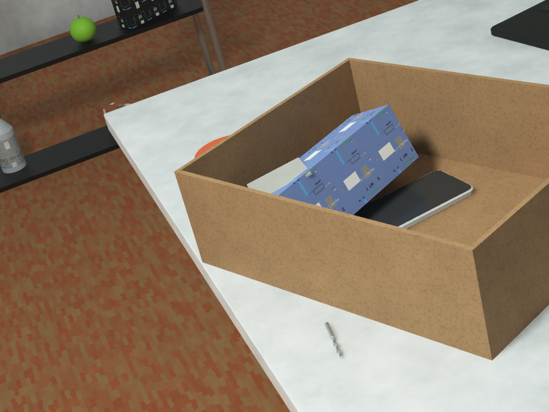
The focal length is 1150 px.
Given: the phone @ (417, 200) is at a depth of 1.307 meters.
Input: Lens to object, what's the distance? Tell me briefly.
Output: Using the given value, 1.307 meters.
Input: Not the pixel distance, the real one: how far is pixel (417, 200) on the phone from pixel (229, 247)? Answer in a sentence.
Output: It comes to 0.222 meters.
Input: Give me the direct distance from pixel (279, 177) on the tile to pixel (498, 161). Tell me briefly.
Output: 0.263 meters
